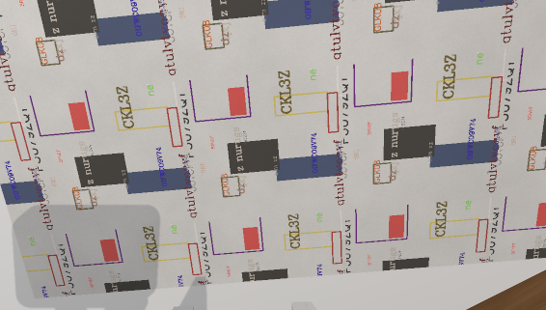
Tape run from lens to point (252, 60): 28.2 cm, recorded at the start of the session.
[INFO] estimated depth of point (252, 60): 28.2 cm
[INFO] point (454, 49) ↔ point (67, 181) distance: 24.8 cm
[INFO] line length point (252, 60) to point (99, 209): 13.9 cm
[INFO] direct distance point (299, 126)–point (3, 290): 23.7 cm
